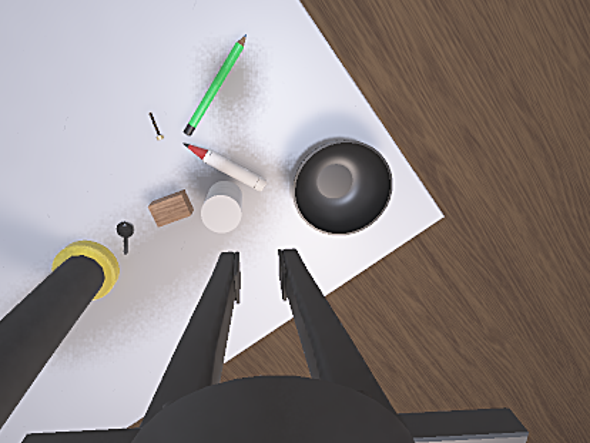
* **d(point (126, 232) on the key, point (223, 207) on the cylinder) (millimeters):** 169
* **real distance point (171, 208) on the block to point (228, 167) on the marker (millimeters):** 95
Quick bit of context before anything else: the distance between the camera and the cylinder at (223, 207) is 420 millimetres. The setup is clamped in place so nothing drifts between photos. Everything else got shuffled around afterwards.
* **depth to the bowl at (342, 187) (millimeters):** 502
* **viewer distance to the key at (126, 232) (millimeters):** 484
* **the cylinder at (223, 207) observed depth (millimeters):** 420
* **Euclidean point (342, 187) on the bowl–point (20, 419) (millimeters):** 729
